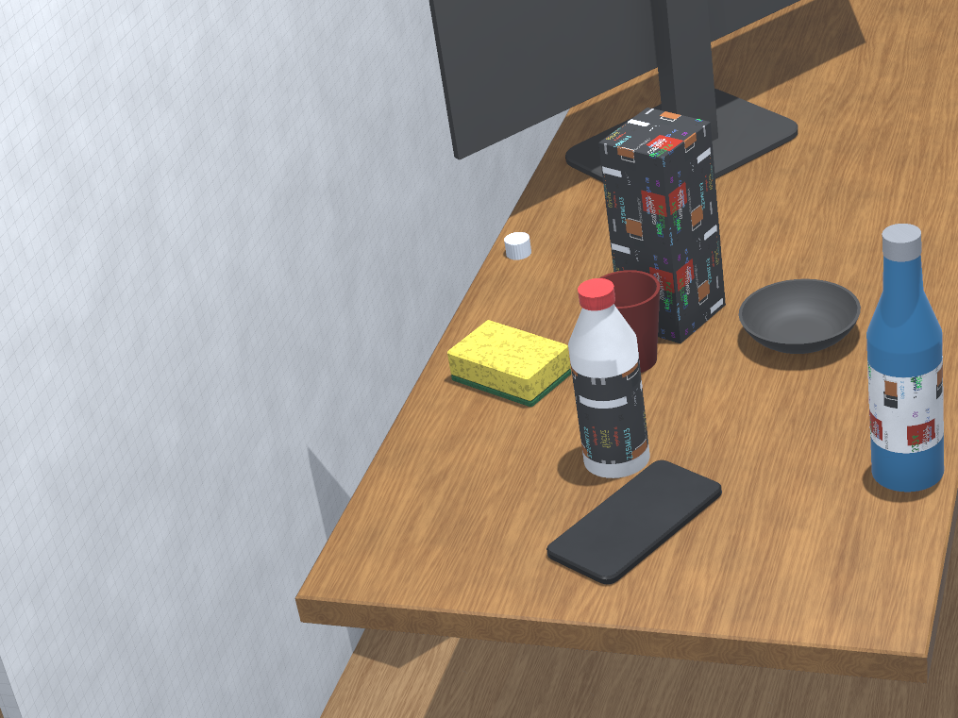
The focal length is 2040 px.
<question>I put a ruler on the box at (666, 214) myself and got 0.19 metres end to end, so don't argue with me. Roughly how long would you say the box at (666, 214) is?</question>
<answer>0.19 metres</answer>
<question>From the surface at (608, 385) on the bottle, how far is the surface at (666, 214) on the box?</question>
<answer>0.19 metres</answer>
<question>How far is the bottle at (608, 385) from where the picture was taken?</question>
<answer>1.48 metres</answer>
